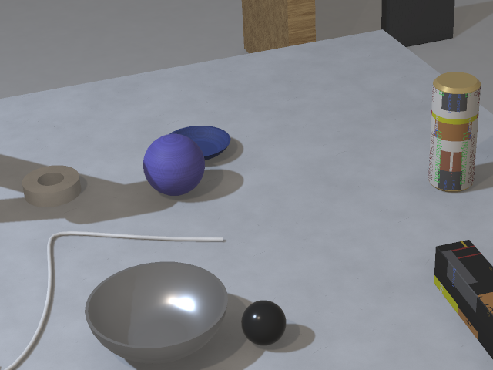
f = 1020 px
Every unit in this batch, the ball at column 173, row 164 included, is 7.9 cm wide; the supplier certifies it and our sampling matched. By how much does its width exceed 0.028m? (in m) 0.051
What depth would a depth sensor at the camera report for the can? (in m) 1.277
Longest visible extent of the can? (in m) 0.156
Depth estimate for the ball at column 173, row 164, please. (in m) 1.303
